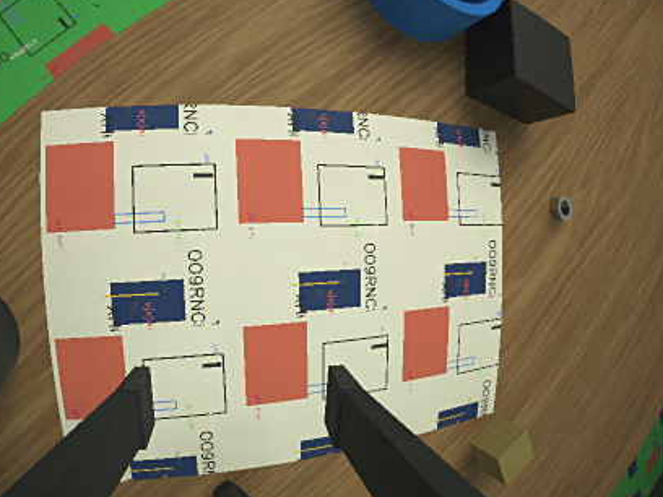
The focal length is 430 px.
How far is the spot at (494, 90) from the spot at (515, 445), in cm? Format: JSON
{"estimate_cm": 24.7}
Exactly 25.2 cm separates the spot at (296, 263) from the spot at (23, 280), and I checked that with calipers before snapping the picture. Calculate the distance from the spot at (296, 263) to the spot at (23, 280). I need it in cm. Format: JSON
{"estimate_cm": 25.2}
